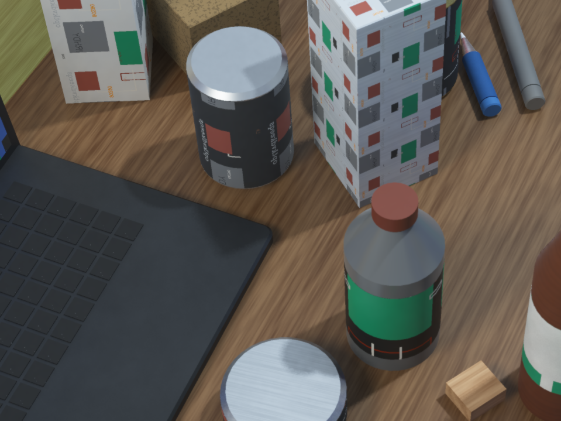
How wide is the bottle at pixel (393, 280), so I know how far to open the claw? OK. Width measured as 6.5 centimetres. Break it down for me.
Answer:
True size = 6.5 cm (as stated)
There's nothing to calculate: the width is 6.5 cm.
